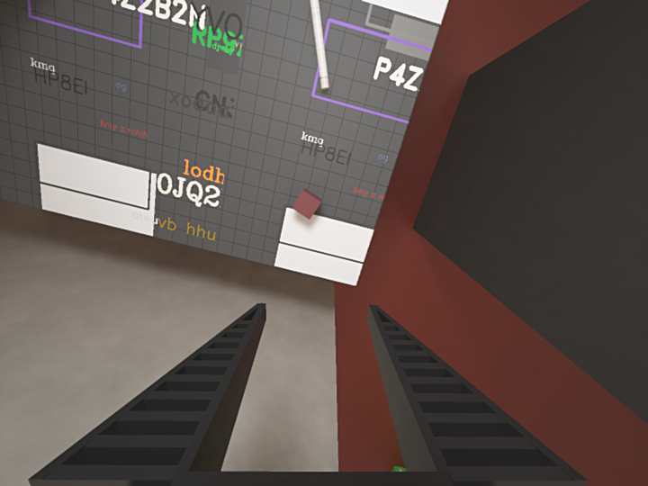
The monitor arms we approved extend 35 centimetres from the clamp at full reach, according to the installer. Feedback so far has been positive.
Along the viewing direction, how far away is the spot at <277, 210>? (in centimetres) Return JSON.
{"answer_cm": 42}
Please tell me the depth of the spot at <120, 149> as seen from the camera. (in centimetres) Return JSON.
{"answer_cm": 39}
